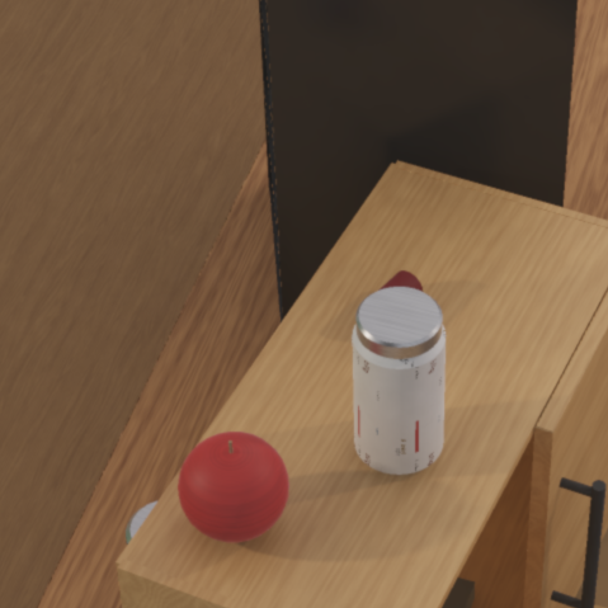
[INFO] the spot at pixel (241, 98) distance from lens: 3.3 meters
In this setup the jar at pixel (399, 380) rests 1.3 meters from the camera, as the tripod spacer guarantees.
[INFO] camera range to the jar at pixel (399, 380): 1.3 meters
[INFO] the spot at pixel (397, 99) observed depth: 1.6 meters
